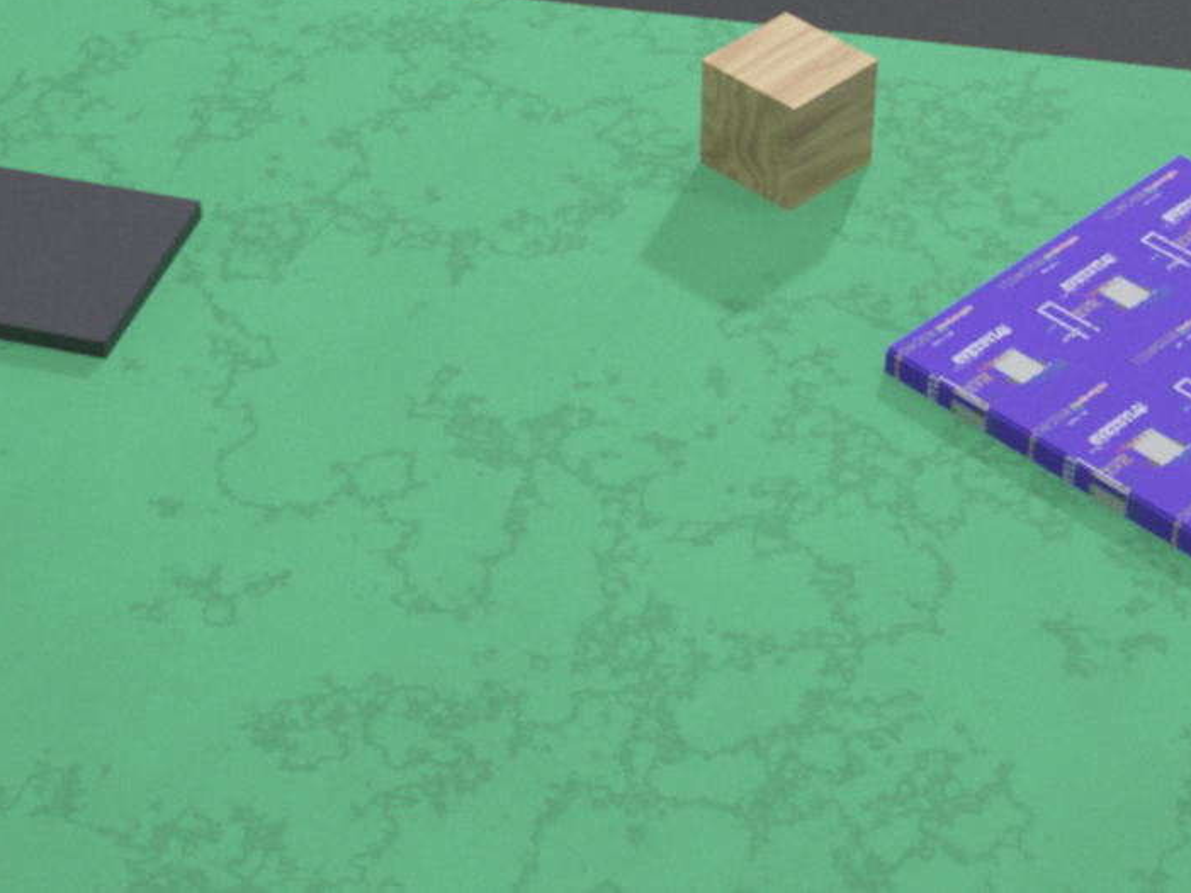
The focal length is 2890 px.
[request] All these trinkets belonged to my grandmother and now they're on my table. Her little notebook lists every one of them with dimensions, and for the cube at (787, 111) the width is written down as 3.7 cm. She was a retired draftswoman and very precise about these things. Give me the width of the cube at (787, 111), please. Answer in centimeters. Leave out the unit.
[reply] 3.7
